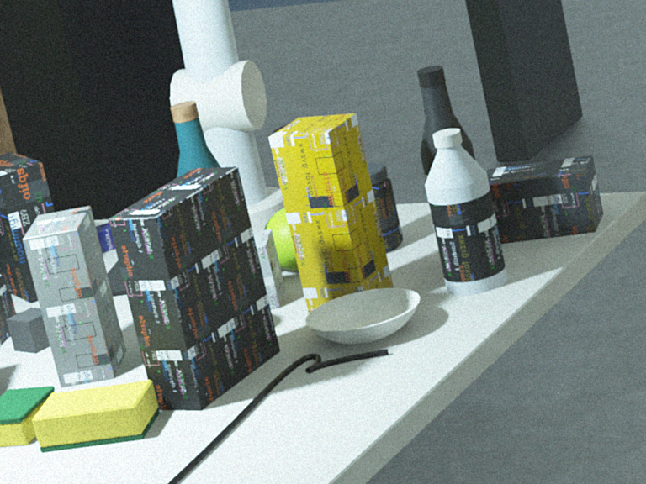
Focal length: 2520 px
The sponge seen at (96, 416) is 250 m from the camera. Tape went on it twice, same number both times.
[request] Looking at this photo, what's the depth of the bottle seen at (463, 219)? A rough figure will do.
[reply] roughly 274 centimeters
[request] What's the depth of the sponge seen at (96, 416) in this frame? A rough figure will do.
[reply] About 254 centimeters, going by the photo. Is 250 m a typo?
